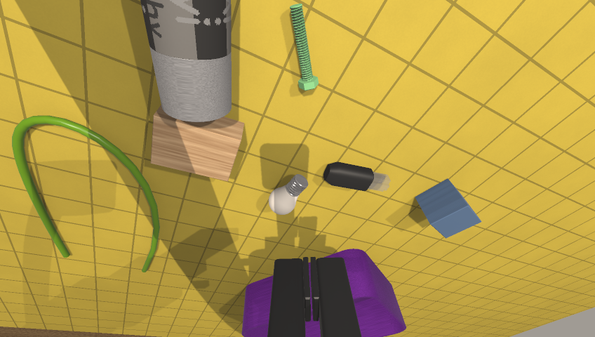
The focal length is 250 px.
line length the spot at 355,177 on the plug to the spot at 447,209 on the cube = 3 inches
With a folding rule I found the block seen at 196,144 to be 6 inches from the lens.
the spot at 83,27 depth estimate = 5 inches
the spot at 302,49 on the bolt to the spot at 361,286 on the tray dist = 9 inches
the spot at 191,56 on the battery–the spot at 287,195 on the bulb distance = 5 inches
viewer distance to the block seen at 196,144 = 6 inches
